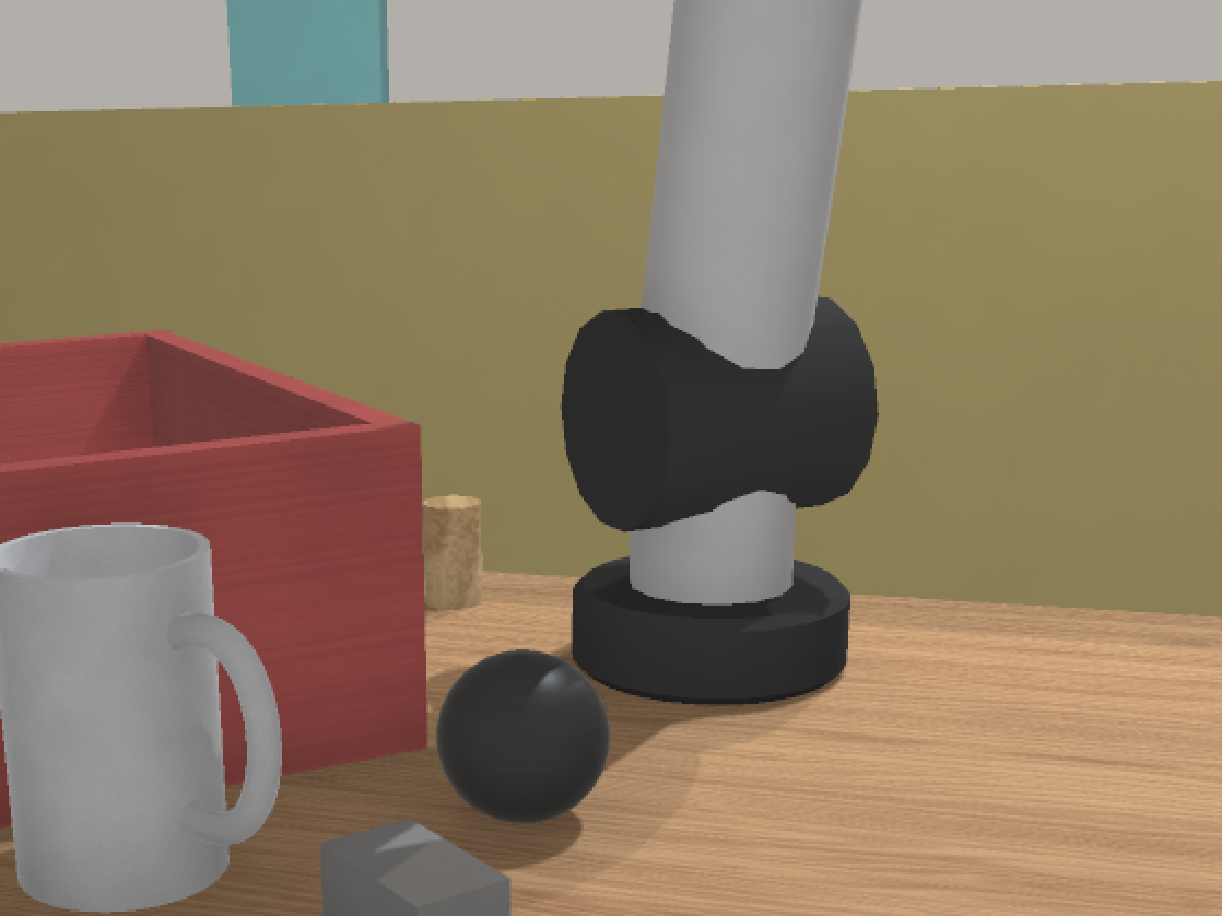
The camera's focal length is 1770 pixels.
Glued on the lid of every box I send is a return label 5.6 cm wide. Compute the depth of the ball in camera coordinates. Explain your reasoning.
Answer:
Actual size ≈ 5.4 cm
Opposite edges: (438, 736), (608, 736)
Size in the image = 608 − 438 = 170 px
Distance = focal length × actual size / size in the image = 1770 × 5.4 / 170 = 56.2 cm
